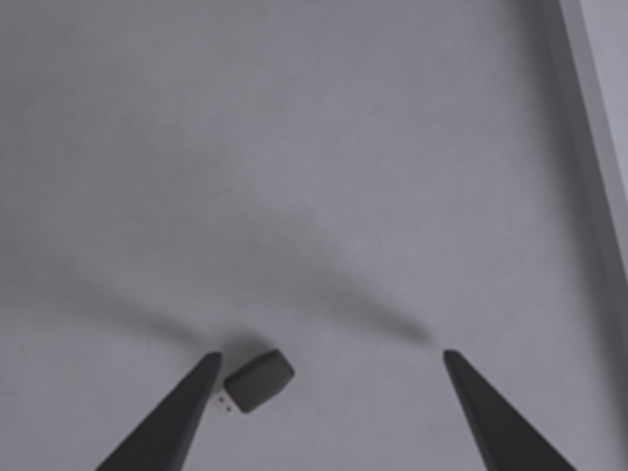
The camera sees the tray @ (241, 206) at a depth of 0.14 metres.
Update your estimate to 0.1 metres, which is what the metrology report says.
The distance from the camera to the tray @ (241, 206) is 0.1 metres.
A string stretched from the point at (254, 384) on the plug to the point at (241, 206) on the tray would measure 0.04 metres.
